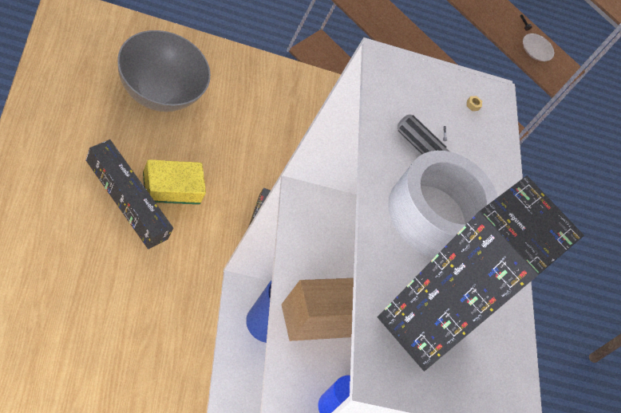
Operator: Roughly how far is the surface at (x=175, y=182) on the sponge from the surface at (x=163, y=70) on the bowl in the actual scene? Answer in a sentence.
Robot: I get 26.9 cm.
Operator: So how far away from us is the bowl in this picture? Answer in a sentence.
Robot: It's roughly 182.8 cm from the lens.
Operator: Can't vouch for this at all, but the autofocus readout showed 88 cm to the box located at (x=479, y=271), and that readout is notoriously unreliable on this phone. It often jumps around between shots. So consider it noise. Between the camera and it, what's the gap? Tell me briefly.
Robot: Around 83.3 cm.
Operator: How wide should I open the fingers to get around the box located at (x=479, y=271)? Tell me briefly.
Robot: 6.9 cm or so.
